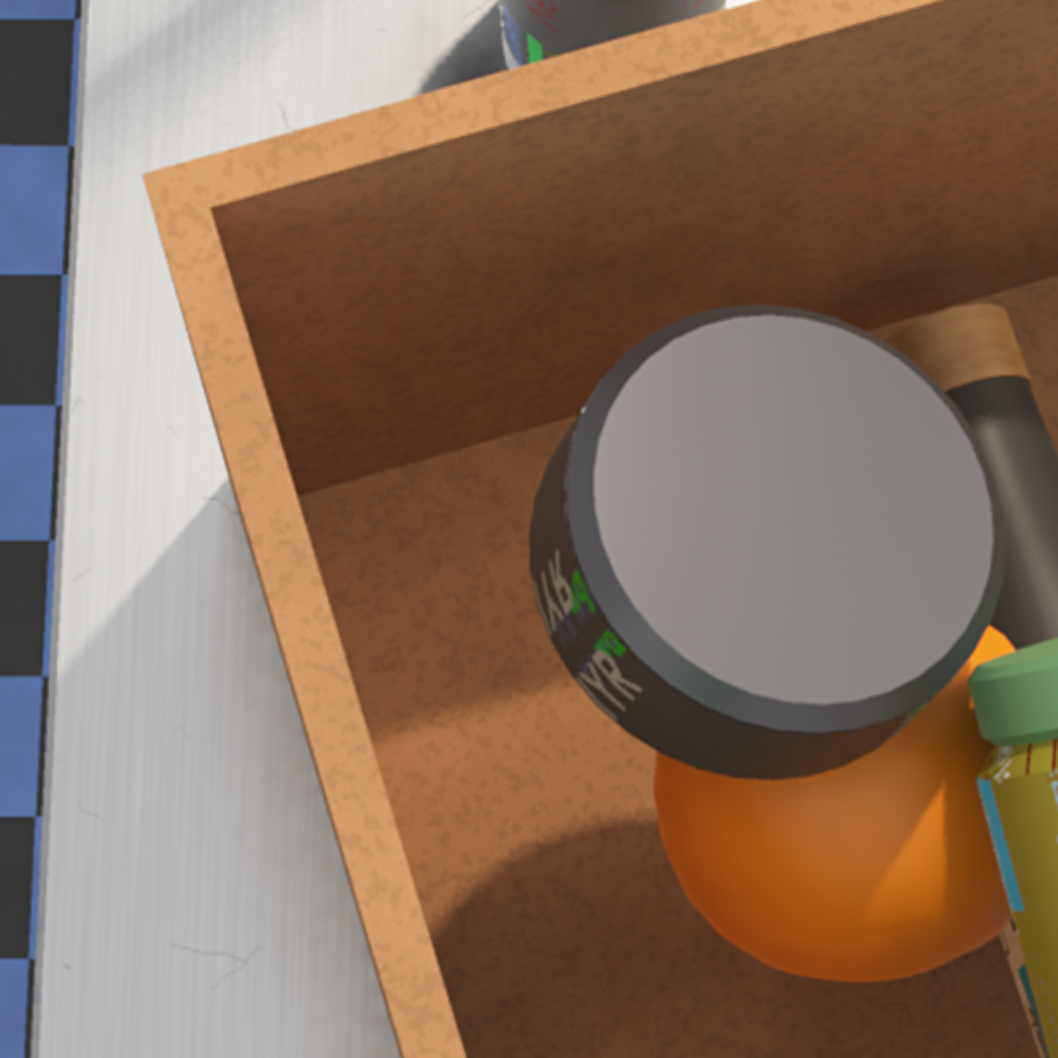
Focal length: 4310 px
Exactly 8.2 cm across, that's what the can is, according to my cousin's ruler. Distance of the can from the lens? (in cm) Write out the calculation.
True size ≈ 8.2 cm (from the question)
Opposite edges: (598, 706), (929, 376)
Size in the image = √((929 − 598)² + (706 − 376)²) = 467 px
Depth = focal length × true size / size in the image = 4310 × 8.2 / 467 = 75.7 cm
